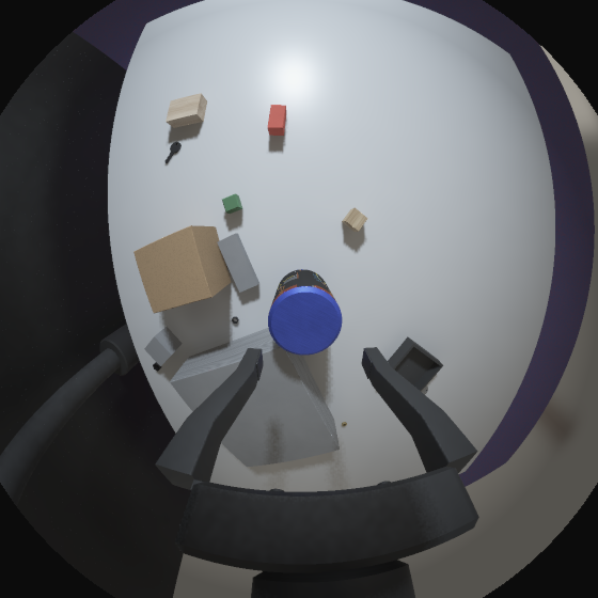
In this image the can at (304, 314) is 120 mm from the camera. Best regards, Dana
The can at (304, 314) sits 120 mm from the camera.
